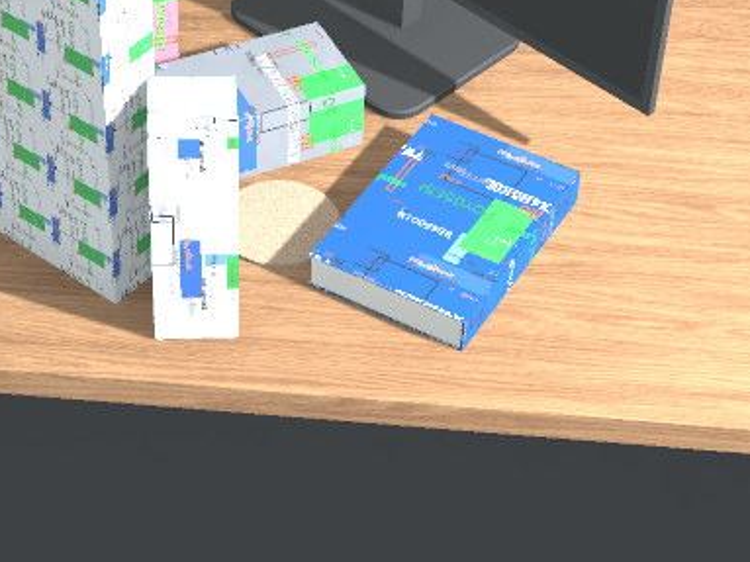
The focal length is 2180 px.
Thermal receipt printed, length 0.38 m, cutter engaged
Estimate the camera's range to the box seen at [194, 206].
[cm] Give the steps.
Physical size ≈ 6.1 cm
Edge pixels: (151, 207), (237, 207)
Apparent size = 237 − 151 = 86 px
Depth = focal length × physical size ÷ apparent size = 2180 × 6.1 ÷ 86 = 154.6 cm
